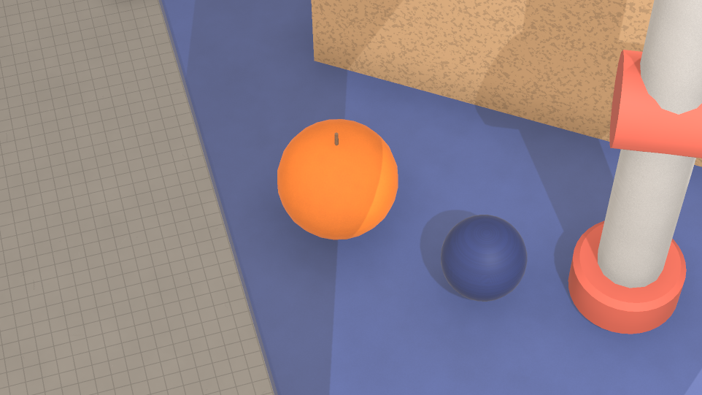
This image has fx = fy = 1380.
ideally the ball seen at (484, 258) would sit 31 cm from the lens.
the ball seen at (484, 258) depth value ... 87.8 cm
